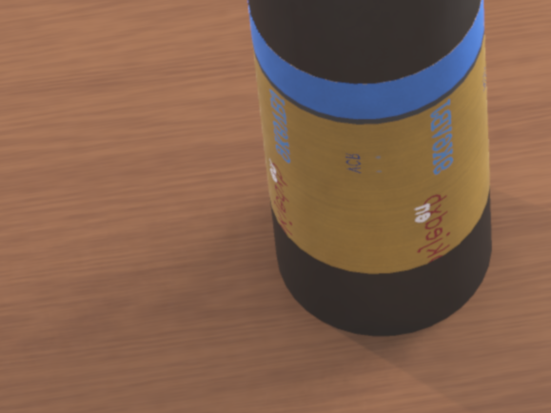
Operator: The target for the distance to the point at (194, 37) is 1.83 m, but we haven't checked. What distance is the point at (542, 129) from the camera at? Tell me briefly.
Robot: The point at (542, 129) sits 1.56 m from the camera.
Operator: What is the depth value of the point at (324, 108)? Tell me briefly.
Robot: The z-distance from the camera to the point at (324, 108) is 1.41 m.
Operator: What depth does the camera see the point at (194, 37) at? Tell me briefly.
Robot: The camera sees the point at (194, 37) at a depth of 1.6 m.
